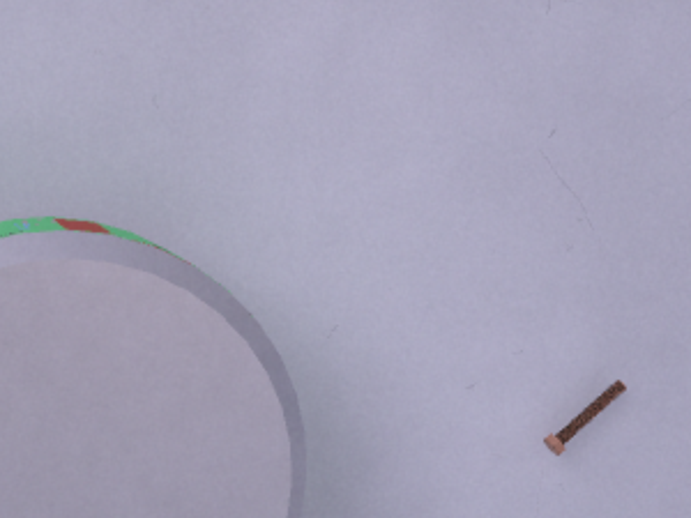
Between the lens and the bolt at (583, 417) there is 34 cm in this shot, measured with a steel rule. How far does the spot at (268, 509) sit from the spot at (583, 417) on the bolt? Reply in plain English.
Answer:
I get 11.8 cm.
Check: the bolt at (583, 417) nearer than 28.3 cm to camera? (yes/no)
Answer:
No
